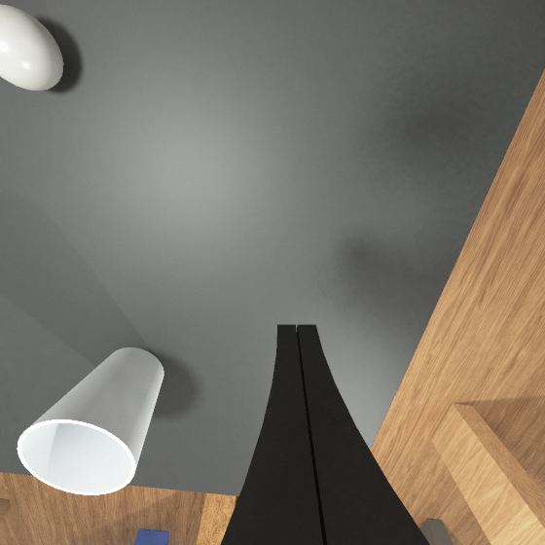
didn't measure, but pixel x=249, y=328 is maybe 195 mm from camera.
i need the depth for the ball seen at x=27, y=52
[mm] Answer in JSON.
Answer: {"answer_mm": 153}
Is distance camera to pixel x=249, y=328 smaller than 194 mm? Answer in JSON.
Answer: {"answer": false}
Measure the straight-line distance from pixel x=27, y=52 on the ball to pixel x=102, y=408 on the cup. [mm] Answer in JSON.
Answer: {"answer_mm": 227}
